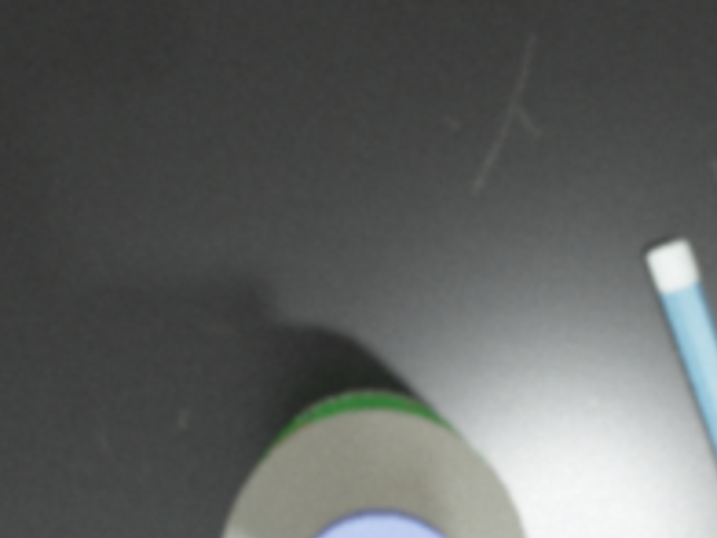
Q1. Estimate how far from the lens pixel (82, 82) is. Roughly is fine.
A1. Its depth is about 39 centimeters.

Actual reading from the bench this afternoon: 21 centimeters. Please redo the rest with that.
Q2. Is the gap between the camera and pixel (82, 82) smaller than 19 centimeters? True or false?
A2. False

